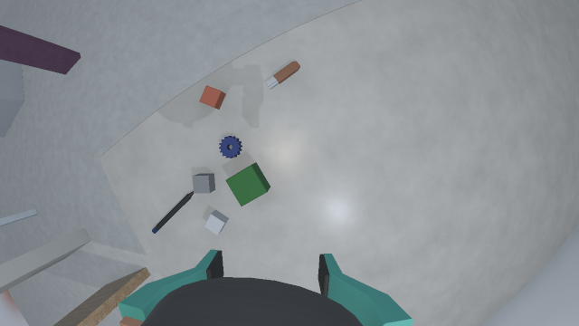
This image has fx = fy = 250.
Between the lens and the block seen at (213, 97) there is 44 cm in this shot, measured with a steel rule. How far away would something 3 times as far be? 132 cm
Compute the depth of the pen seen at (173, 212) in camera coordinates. 48.6 cm
